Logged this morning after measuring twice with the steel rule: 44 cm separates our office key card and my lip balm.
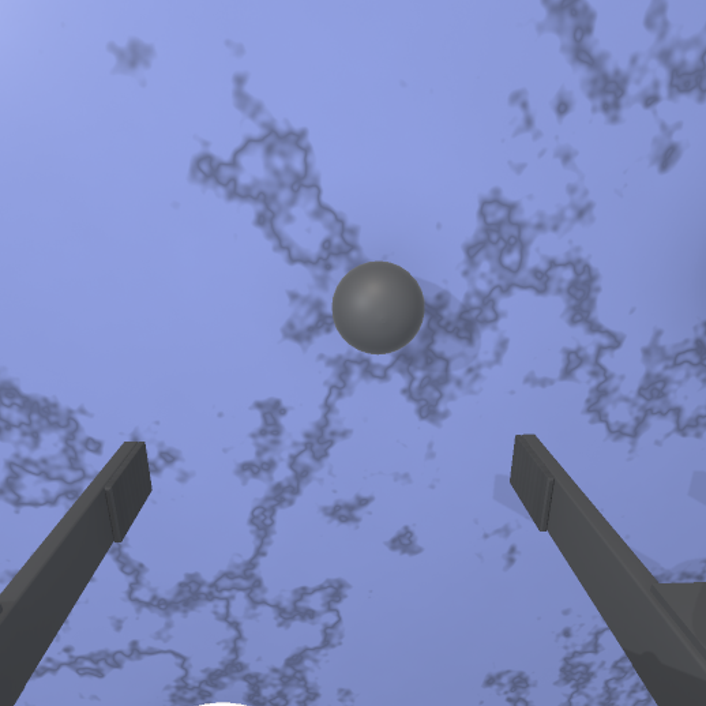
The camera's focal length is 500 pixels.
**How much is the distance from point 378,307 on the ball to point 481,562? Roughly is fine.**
18 cm

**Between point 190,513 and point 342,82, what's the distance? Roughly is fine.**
22 cm

